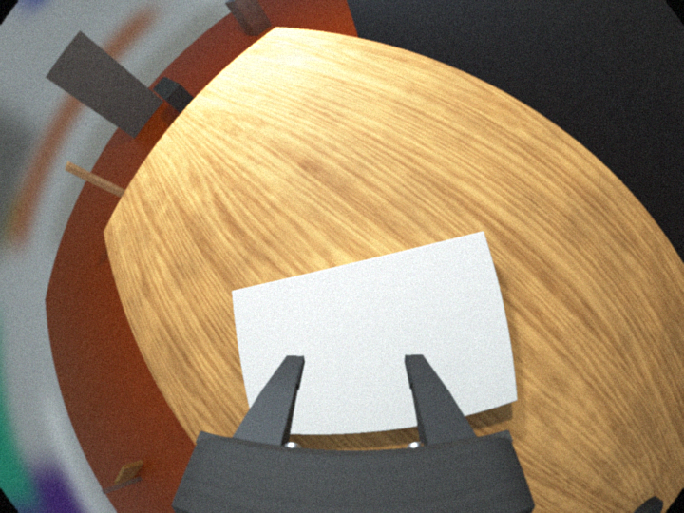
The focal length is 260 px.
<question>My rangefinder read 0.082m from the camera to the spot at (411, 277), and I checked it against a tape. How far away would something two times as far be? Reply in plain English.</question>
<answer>That would be 0.164m.</answer>
